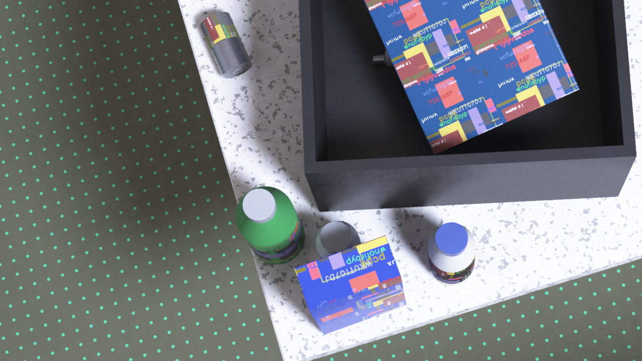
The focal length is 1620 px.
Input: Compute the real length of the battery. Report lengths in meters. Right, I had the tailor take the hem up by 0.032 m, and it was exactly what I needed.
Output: The longest visible dimension of the battery is 0.07 m.
